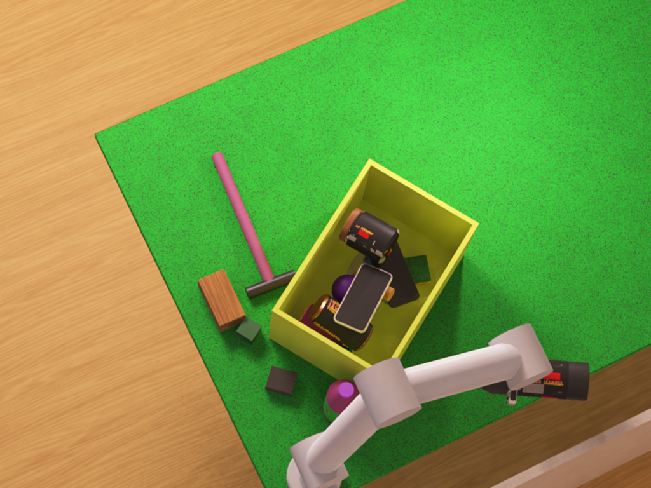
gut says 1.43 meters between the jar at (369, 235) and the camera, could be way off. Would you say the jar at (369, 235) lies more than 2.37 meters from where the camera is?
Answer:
Yes
